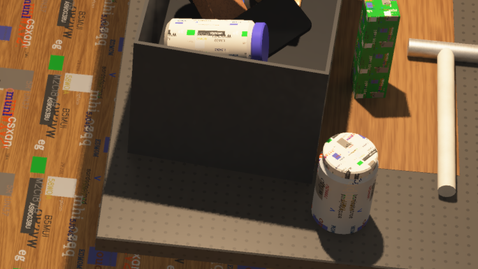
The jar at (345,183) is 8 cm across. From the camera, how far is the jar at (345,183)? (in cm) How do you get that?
Physical span ≈ 8.0 cm (as stated)
Endpoints: (316, 178), (374, 188)
Span in pixels = √((374 − 316)² + (188 − 178)²) = 59 px
Focal length ≈ 2030 px
Depth = focal length × physical span / span in pixels = 2030 × 8.0 / 59 = 275.3 cm
